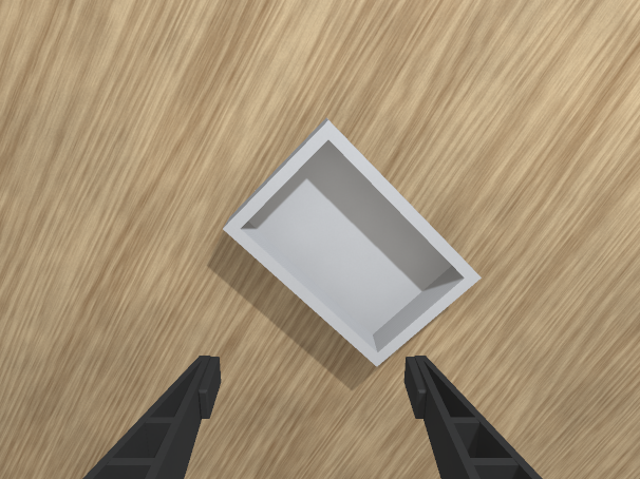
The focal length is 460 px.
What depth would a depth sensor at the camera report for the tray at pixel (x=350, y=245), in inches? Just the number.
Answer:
9
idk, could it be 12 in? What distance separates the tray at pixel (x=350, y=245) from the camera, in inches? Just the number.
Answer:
9
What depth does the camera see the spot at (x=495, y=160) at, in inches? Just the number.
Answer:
8
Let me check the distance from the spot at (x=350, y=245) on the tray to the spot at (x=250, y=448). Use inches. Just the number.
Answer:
5
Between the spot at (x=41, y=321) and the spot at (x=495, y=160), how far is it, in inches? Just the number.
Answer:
9
